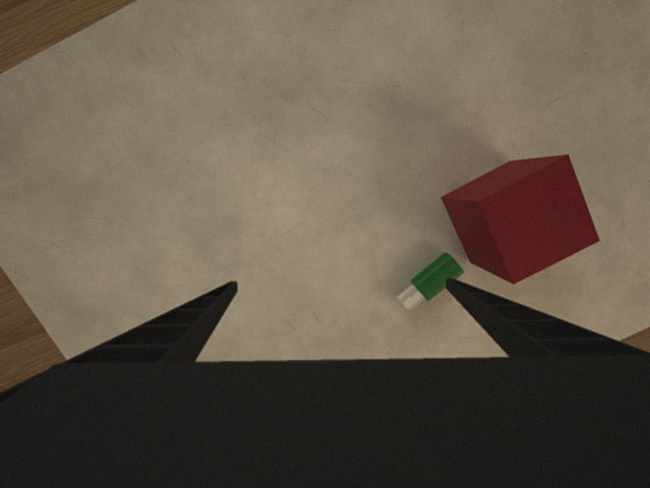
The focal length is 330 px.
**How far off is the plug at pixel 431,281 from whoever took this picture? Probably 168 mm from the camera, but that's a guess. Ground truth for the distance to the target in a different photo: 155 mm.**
230 mm.

